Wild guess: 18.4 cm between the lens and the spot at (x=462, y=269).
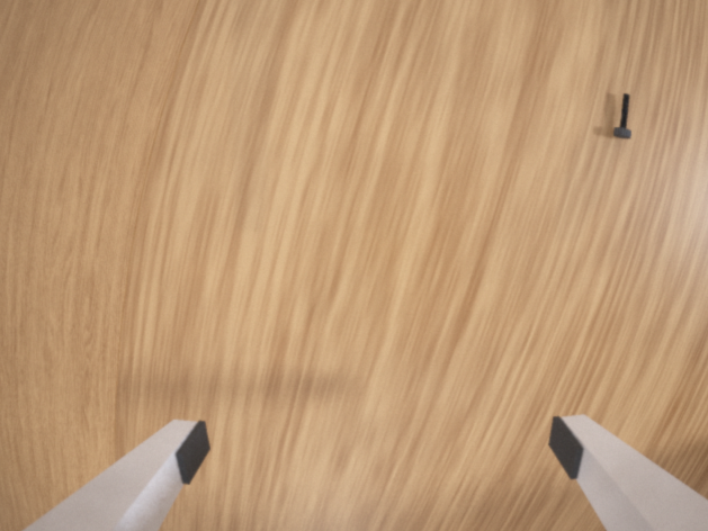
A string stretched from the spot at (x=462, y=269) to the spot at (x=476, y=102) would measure 6.2 cm.
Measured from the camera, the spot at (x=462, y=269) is 16.1 cm away.
